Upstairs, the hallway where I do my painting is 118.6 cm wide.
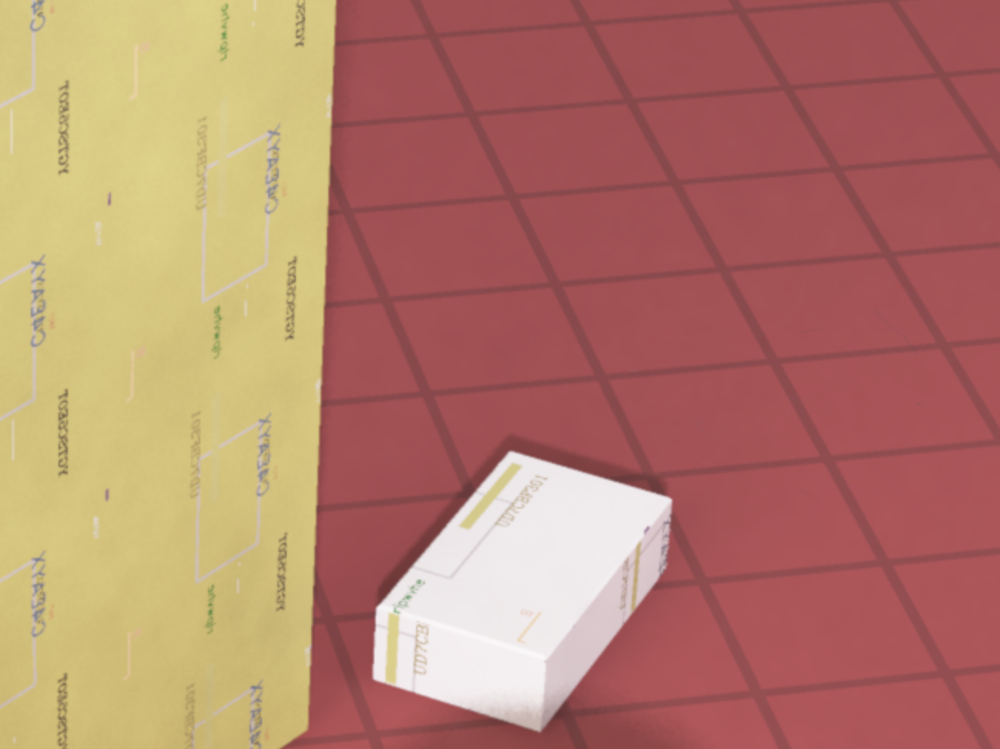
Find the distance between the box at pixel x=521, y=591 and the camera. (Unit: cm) About 113.7 cm.
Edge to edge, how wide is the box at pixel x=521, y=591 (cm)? Approximately 4.9 cm.
